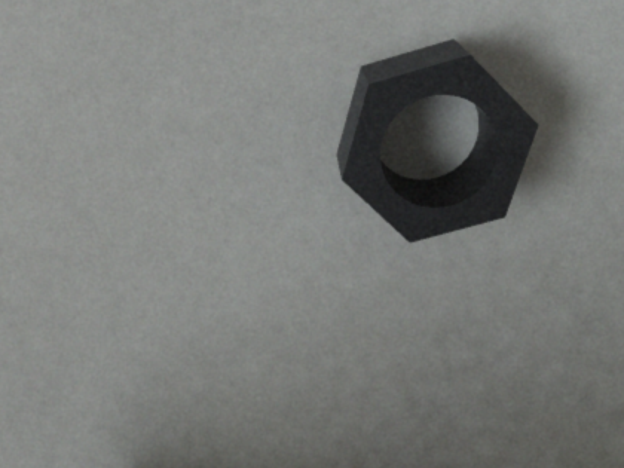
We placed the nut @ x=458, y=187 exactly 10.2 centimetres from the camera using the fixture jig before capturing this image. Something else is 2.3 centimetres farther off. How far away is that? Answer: It works out to 12.5 centimetres.
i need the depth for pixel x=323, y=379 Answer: The camera is 11.7 centimetres from pixel x=323, y=379.
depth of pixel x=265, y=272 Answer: It's 11.1 centimetres away.
